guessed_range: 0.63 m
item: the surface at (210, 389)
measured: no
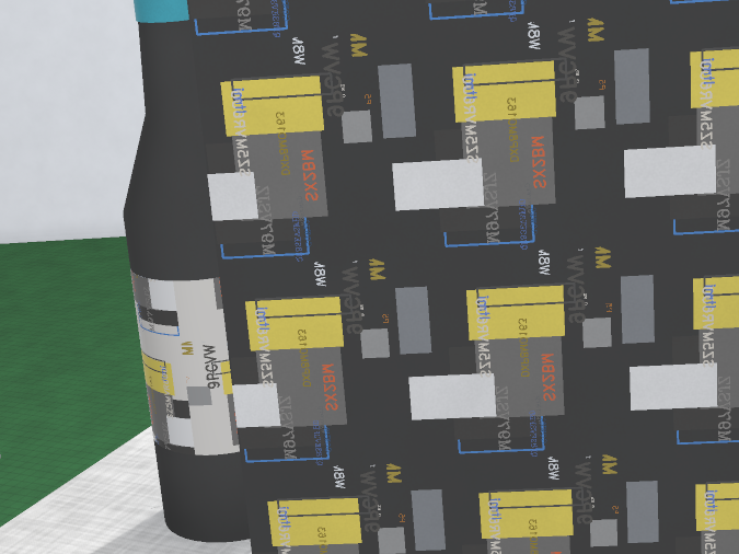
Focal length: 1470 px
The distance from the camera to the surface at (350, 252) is 0.41 m.
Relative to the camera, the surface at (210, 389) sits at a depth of 0.59 m.
